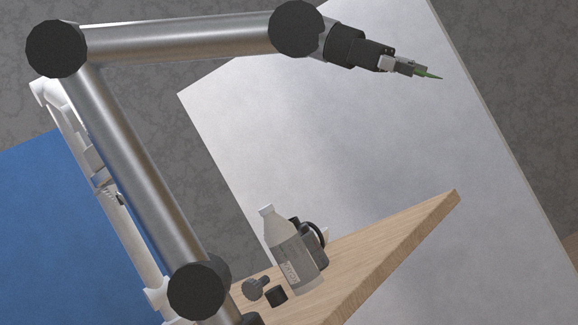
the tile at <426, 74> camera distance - 1.66m
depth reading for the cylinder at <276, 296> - 1.89m
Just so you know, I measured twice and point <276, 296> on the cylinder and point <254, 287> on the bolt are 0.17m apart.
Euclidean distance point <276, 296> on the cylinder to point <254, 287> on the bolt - 0.17m
